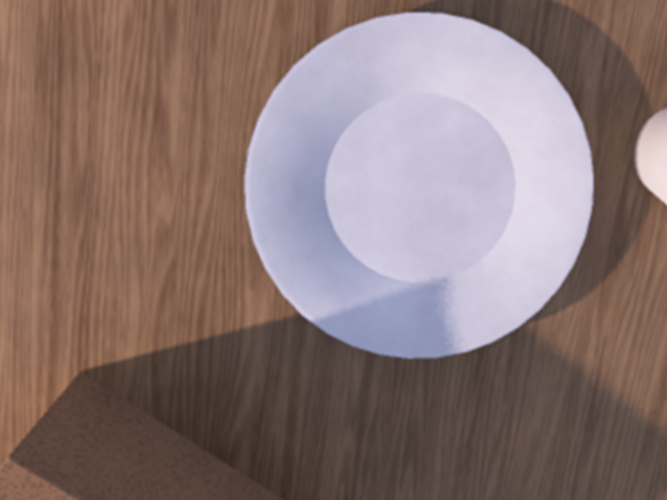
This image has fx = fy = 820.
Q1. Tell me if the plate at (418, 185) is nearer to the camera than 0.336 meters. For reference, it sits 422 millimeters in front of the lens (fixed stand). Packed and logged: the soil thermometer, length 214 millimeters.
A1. No.

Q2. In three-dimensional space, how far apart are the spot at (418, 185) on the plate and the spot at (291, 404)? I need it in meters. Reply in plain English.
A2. It comes to 0.14 meters.

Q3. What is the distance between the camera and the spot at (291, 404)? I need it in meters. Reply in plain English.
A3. 0.457 meters.

